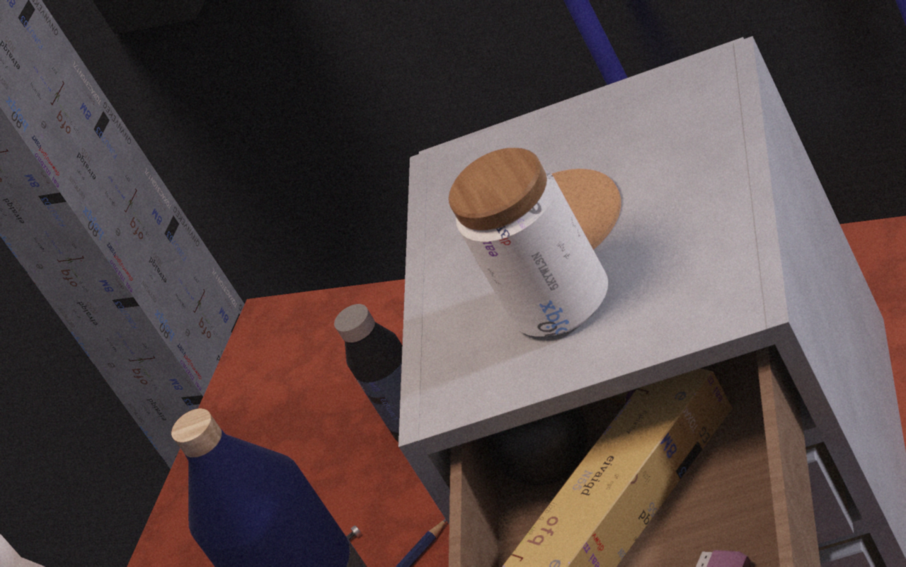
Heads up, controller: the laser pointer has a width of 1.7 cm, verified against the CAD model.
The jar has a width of 7 cm.
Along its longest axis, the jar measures 13 cm.
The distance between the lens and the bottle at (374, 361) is 212 cm.
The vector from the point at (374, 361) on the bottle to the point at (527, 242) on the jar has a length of 47 cm.
